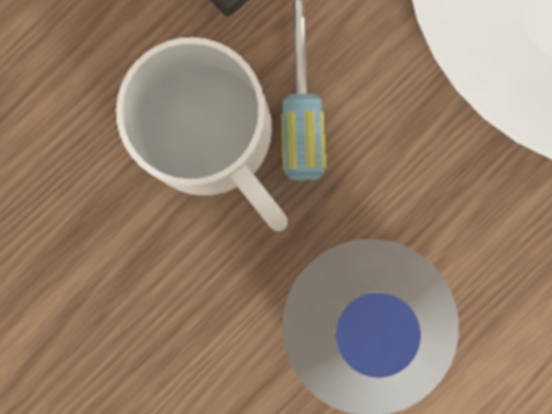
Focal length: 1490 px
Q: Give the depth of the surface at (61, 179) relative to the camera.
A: approx. 83.7 centimetres
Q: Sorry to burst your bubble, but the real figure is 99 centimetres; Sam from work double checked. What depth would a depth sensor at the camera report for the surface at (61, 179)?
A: 99 centimetres
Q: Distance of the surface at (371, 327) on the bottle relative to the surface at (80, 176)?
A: approx. 41 centimetres
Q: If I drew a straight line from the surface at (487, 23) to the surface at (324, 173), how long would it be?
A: approx. 14.6 centimetres
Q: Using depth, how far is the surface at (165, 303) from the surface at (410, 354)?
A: approx. 38.4 centimetres
